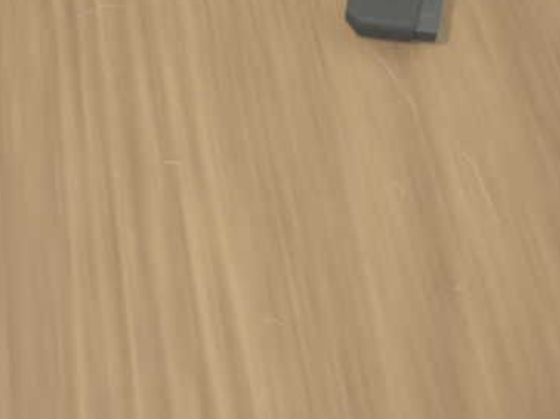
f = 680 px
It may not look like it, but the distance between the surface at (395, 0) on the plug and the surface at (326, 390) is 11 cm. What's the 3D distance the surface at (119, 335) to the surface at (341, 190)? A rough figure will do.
The segment joining the surface at (119, 335) and the surface at (341, 190) has a length of 7 cm.

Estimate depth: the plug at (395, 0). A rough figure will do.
The z-distance from the camera to the plug at (395, 0) is 20 cm.

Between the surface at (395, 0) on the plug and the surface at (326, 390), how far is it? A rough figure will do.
A straight line from the surface at (395, 0) on the plug to the surface at (326, 390) would be 11 cm long.

